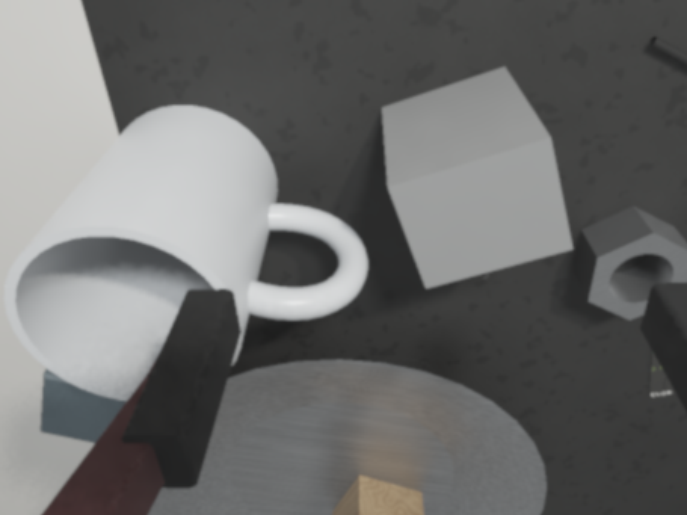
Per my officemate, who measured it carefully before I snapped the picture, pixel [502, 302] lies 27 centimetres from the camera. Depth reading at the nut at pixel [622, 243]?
about 22.6 centimetres

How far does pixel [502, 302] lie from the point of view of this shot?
27 centimetres

